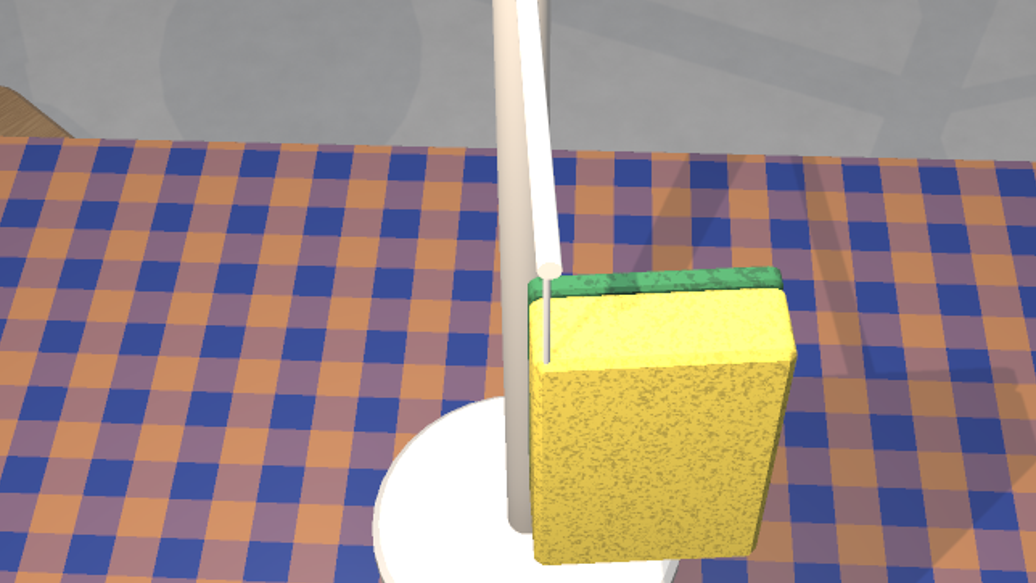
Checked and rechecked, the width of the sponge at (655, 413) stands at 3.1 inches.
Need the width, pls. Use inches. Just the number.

3.1

